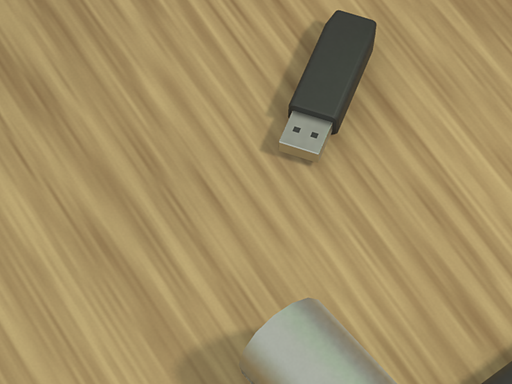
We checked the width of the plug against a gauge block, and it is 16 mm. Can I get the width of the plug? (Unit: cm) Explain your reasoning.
Physical size = 1.6 cm (as stated)
So the width is 1.6 cm.
